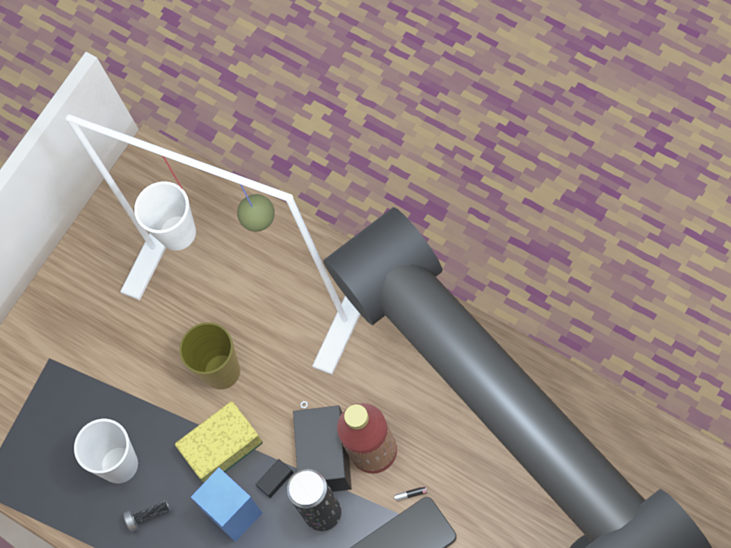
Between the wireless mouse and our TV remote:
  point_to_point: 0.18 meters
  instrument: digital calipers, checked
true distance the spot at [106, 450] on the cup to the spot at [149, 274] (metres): 0.27
